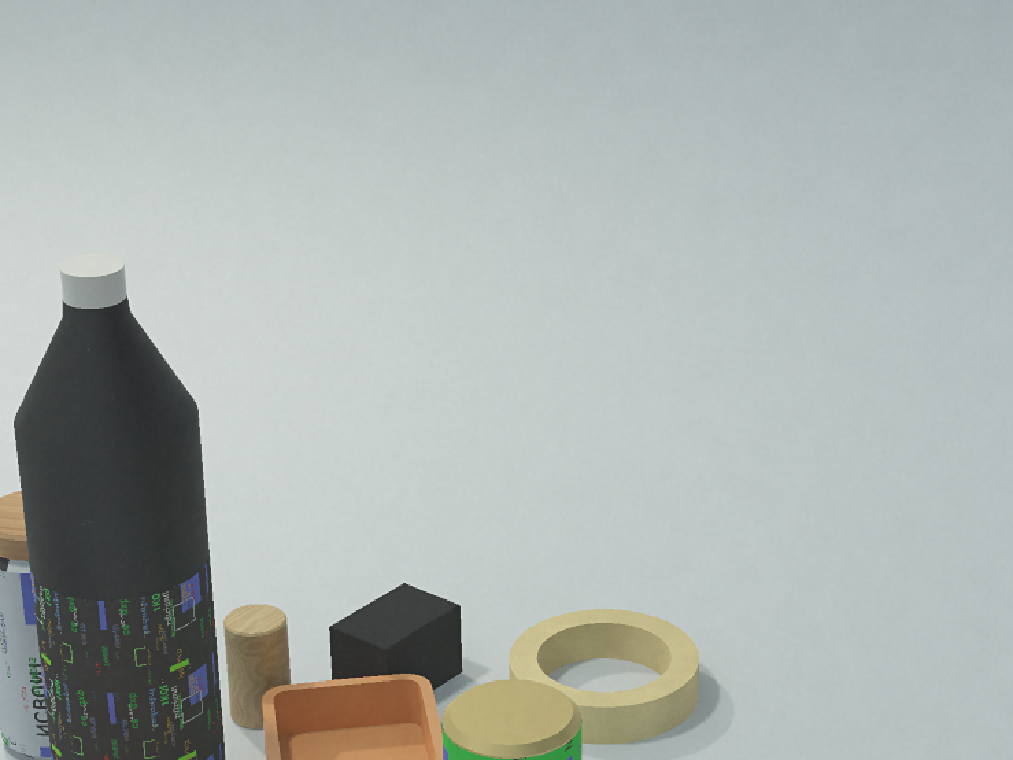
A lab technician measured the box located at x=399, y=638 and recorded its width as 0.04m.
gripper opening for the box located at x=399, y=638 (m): 0.04
